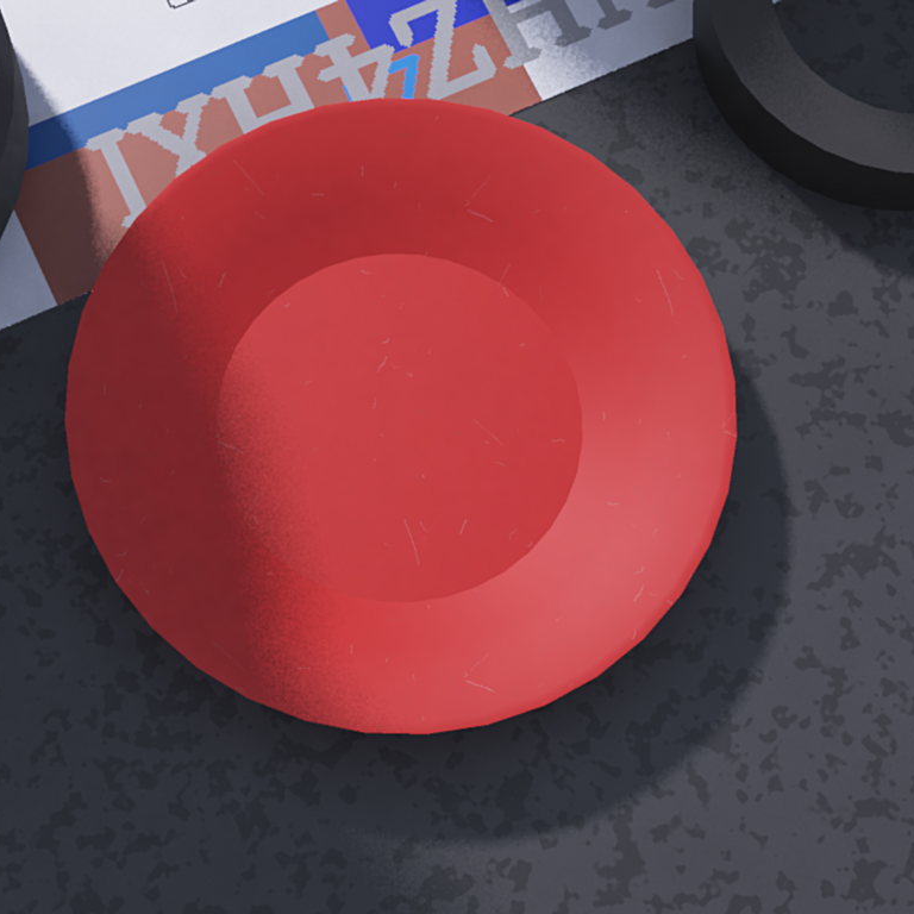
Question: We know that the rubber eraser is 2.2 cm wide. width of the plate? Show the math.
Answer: Depth: about 53.2 cm
Edge pixels: (66, 408), (735, 423)
Size in the image = sqrt((735 - 66)^2 + (423 - 408)^2) = 669 px
Focal length: about 2110 px
Physical size = depth * size in the image / focal length = 53.2 * 669 / 2110 = 16.9 cm
